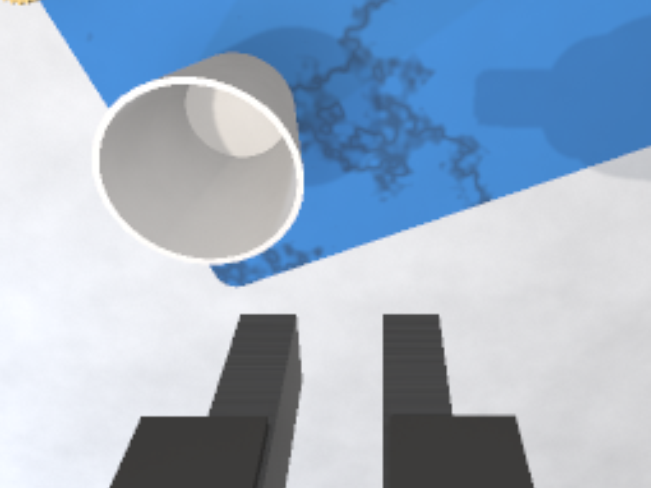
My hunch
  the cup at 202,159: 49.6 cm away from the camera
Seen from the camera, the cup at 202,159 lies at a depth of 32.2 cm.
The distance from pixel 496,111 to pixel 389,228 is 9.6 cm.
